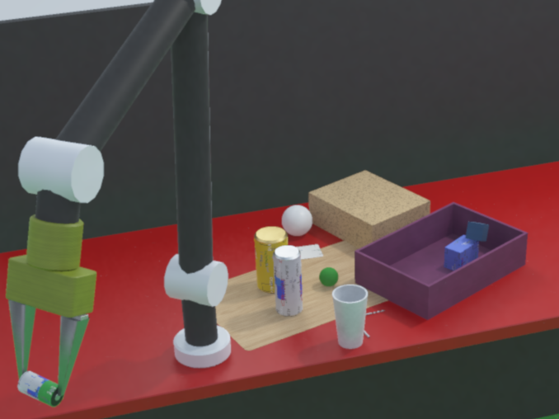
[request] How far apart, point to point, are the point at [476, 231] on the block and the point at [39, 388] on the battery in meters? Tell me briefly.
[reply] My estimate is 1.06 m.
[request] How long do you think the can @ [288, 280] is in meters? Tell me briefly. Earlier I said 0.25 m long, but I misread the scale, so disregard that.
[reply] I'd say 0.14 m.
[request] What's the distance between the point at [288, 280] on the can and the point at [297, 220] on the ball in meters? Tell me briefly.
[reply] Around 0.32 m, point to point.
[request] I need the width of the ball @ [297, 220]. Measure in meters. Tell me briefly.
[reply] Around 0.06 m across.
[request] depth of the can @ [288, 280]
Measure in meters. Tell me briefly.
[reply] 2.23 m, roughly.
